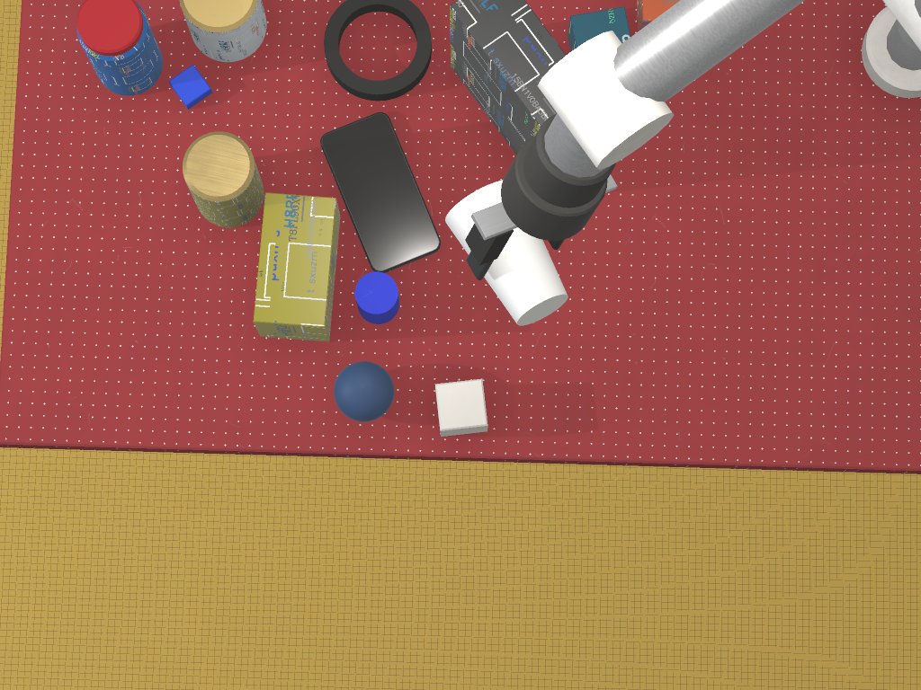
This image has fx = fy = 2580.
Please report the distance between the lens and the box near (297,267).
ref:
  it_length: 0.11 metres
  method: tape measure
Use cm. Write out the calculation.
True span = 11.0 cm (given)
Edges: (290, 338), (303, 195)
Span in pixels = √((303 − 290)² + (338 − 195)²) = 144 px
Distance = focal length × true span / span in pixels = 2580 × 11.0 / 144 = 197.1 cm
